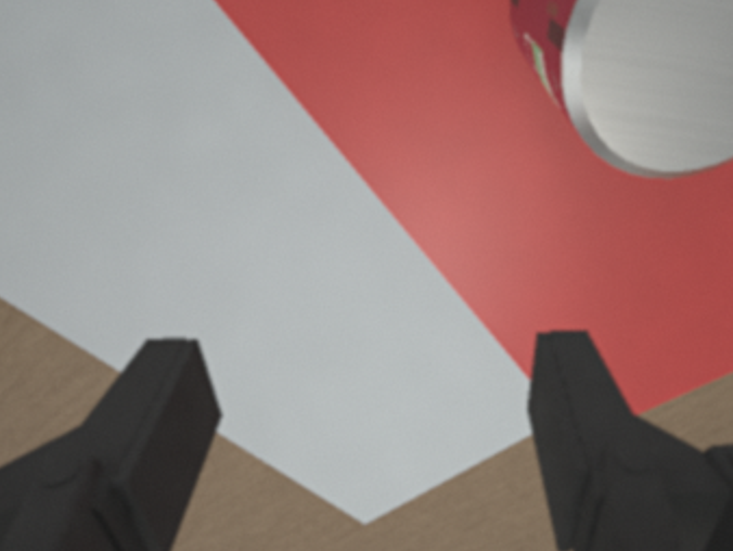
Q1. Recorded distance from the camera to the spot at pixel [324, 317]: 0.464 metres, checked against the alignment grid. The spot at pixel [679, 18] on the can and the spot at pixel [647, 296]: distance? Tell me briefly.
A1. 0.287 metres

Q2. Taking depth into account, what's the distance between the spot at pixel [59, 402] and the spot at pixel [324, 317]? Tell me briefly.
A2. I get 2.109 metres.

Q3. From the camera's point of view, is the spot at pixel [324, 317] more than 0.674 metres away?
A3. No.

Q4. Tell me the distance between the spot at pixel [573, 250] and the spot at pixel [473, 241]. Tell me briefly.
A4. I get 0.077 metres.

